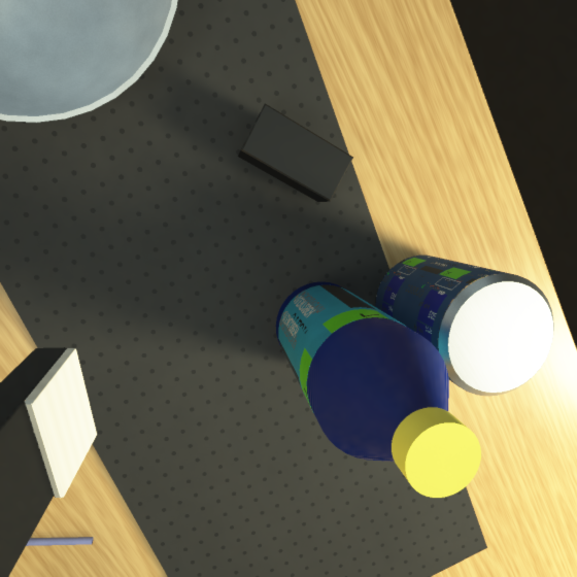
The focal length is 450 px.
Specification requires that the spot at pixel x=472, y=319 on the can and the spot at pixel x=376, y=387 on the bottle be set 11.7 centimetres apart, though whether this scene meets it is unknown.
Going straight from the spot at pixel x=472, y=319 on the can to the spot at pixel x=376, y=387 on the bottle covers 9.2 centimetres.
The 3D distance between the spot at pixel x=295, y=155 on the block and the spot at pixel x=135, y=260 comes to 13.6 centimetres.
